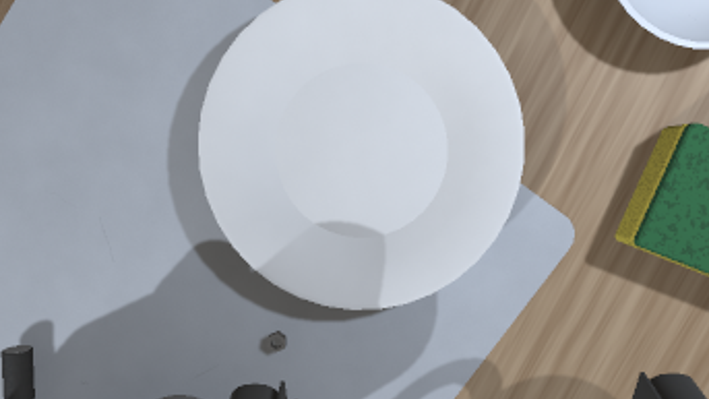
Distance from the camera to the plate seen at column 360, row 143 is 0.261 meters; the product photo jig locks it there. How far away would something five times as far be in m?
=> It works out to 1.305 meters.
